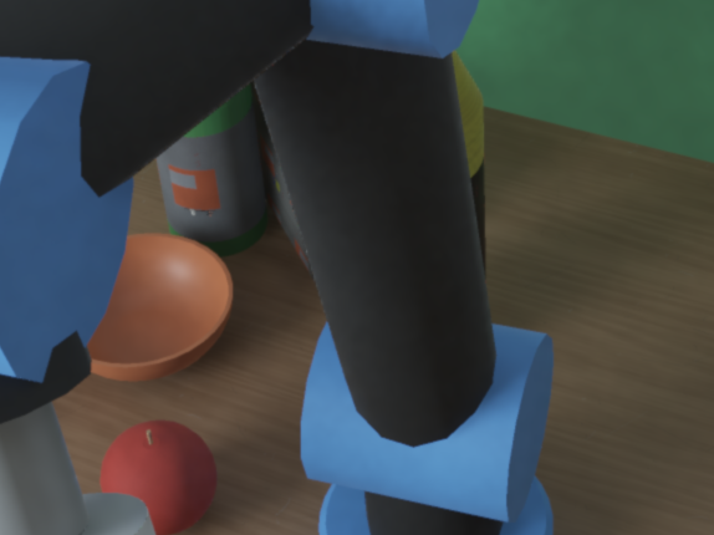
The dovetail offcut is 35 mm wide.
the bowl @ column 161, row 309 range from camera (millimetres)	1176
